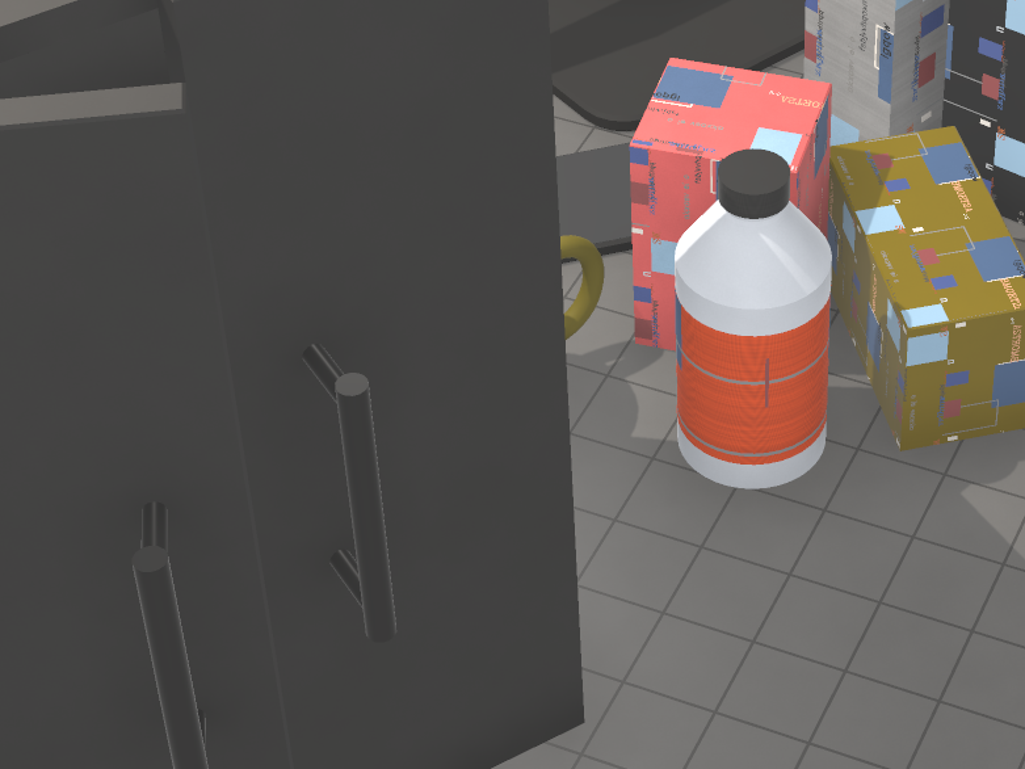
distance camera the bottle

46.5 inches

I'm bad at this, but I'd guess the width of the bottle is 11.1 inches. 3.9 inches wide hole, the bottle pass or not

yes

